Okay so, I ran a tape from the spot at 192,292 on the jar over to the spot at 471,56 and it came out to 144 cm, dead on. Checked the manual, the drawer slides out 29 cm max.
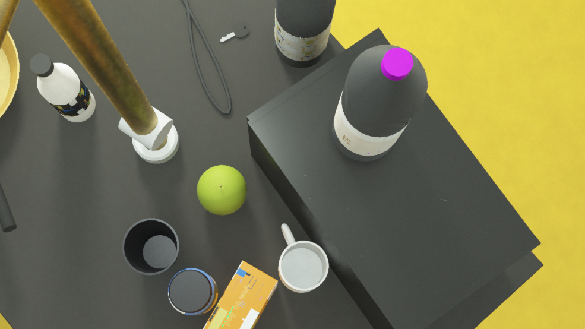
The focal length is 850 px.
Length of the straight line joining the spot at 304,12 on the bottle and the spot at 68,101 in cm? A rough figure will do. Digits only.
50
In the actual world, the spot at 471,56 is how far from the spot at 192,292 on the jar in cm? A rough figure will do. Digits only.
144
